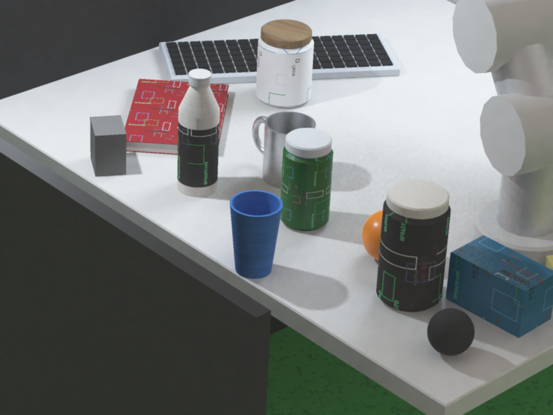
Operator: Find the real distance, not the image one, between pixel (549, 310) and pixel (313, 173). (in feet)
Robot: Looks like 1 ft.
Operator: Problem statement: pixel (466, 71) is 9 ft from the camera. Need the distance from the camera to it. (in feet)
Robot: 9 ft, going by the figure you gave.
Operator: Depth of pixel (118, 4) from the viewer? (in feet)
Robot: 9 ft from the camera.
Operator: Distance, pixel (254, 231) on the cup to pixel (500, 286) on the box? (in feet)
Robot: 1 ft
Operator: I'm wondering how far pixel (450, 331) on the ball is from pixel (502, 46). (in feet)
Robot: It comes to 1 ft.
